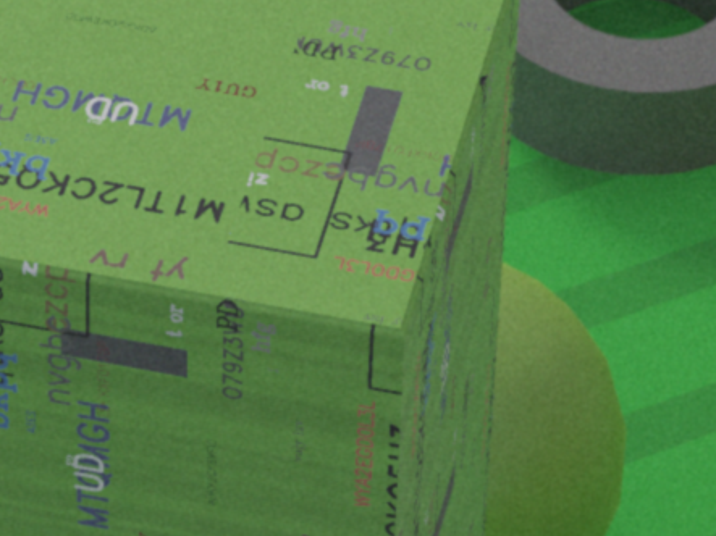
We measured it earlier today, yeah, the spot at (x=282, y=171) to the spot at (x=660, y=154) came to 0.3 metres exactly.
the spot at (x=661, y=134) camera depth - 1.032 metres
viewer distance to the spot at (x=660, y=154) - 1.035 metres
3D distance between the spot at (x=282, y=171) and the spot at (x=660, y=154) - 0.3 metres
